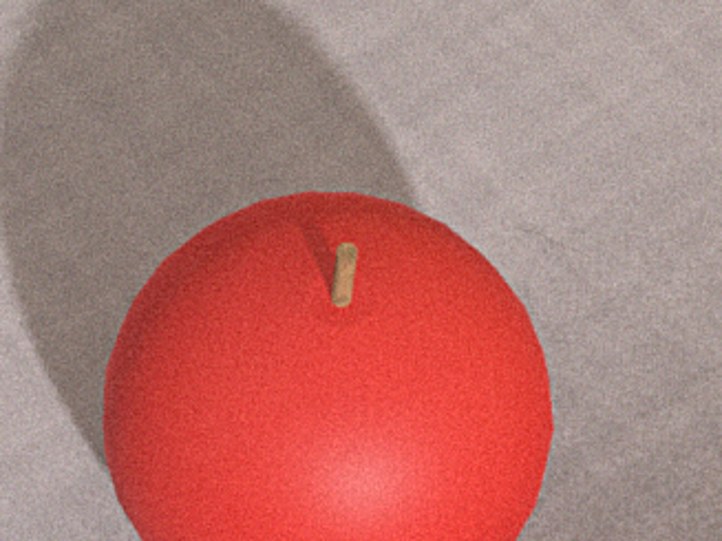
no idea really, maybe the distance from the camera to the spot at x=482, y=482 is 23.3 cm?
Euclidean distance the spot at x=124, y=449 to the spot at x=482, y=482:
4.6 cm
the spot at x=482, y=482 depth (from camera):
28.8 cm
